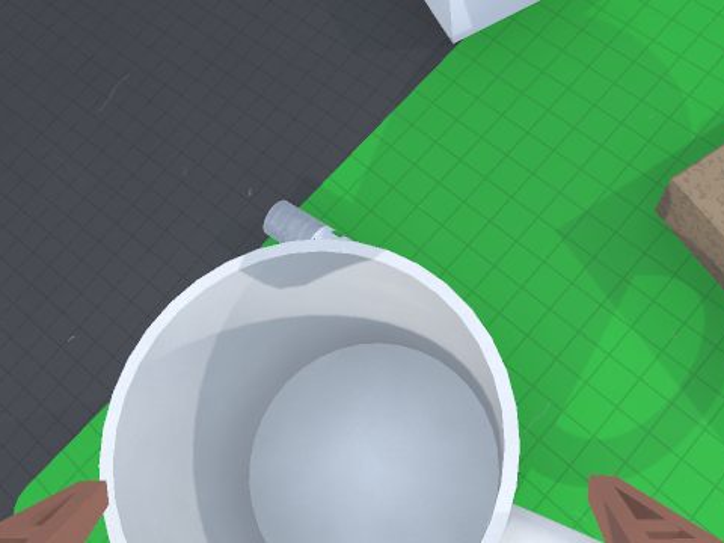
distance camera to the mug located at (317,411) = 23.7 centimetres
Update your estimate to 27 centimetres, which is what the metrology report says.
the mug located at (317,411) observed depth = 27 centimetres
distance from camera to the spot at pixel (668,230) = 27.4 centimetres
